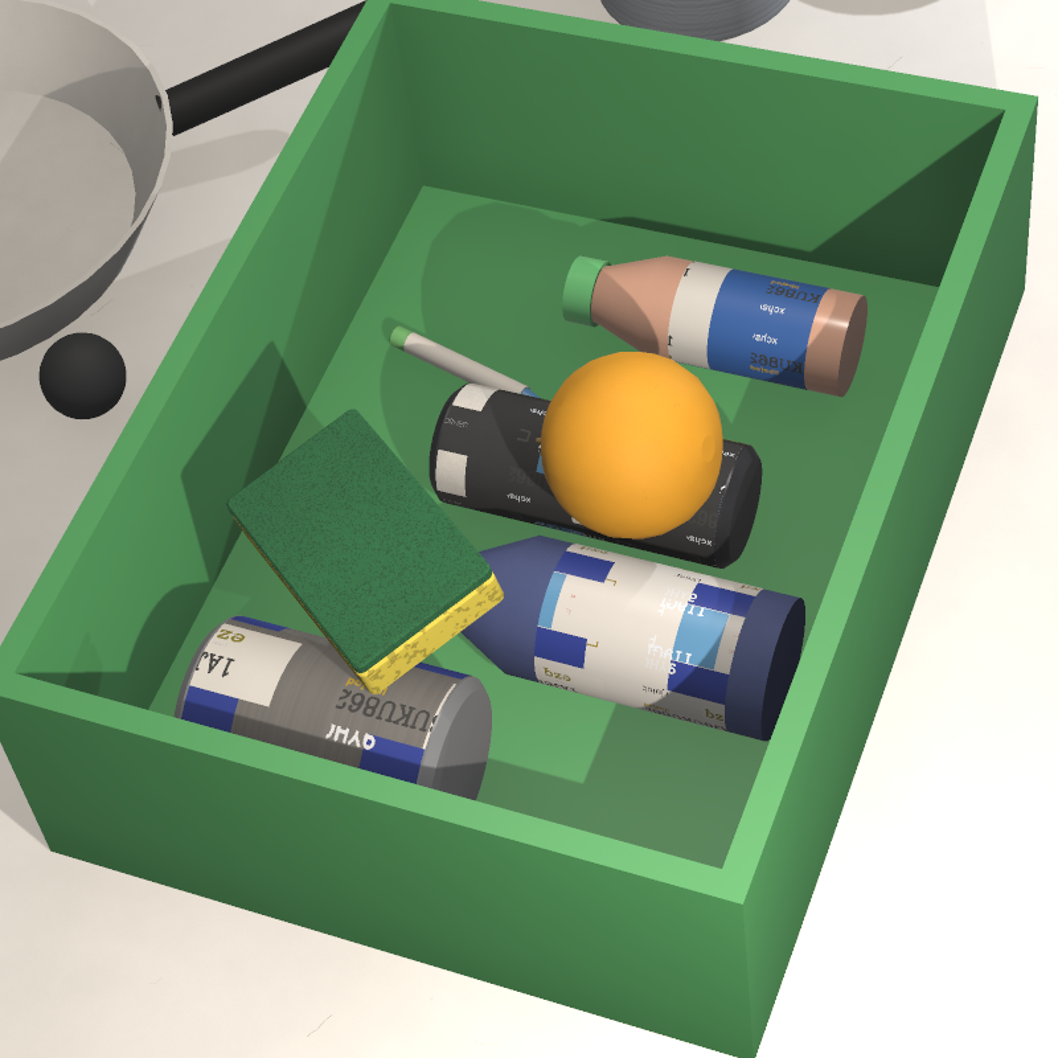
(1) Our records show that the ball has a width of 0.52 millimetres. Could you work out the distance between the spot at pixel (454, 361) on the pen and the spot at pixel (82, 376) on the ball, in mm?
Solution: Roughly 168 millimetres.
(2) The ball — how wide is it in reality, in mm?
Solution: I think there's been a mix-up: it looks like 39 millimetres, not 0.52 millimetres.
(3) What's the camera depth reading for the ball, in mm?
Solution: Its depth is about 1225 millimetres.
